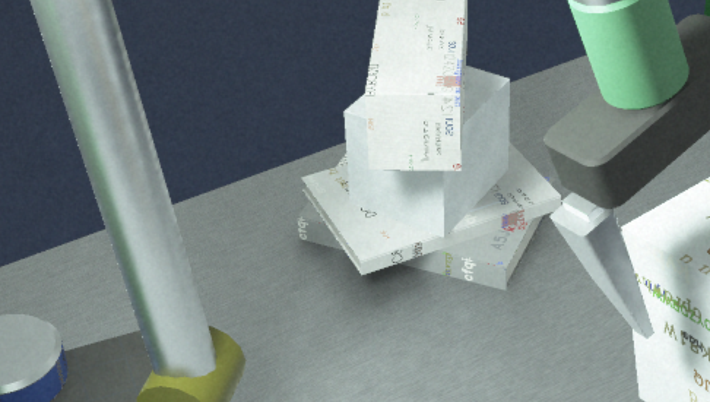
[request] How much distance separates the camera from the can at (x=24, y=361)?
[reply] 1.028 metres.
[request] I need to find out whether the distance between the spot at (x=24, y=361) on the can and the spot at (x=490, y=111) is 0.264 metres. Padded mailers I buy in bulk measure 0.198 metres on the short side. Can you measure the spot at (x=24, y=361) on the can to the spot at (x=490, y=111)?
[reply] 0.404 metres.
